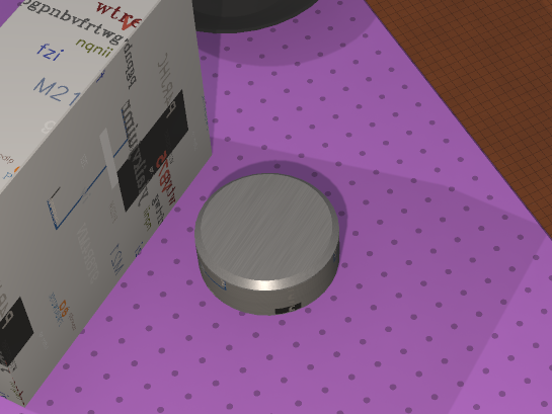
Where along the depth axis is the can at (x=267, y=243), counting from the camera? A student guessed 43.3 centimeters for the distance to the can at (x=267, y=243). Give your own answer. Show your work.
Real size ~ 8.3 cm
Edges: (195, 244), (338, 244)
Size in pixels = 338 - 195 = 143 px
Focal length ~ 1380 px
Depth = focal length * real size / size in pixels = 1380 * 8.3 / 143 = 80.1 cm
